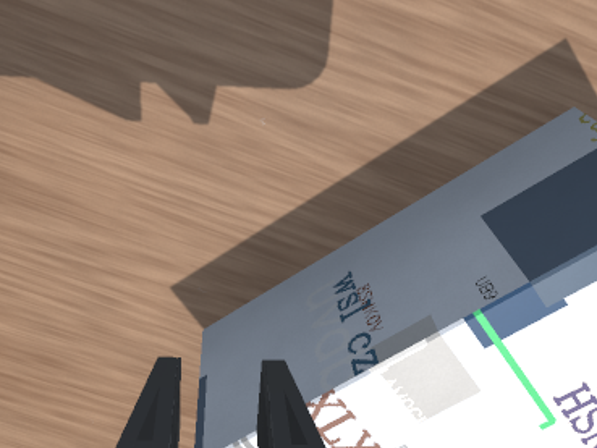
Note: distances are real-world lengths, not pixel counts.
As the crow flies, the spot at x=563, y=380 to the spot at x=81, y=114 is 156 mm.
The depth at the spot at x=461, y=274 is 188 mm.
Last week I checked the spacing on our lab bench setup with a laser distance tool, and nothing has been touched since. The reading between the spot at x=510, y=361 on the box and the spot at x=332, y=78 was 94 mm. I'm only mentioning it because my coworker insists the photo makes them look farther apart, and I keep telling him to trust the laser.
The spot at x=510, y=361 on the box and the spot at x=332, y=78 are 94 mm apart.
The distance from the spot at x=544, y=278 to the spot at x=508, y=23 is 81 mm.
